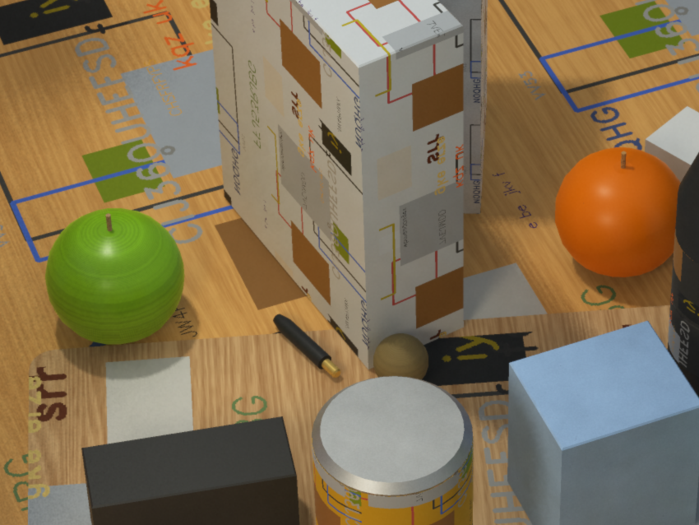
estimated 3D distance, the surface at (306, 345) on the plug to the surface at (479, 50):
0.18 metres
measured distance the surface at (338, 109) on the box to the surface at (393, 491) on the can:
0.21 metres
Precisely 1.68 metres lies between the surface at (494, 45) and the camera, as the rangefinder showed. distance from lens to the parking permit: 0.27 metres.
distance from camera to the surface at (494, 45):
1.68 metres
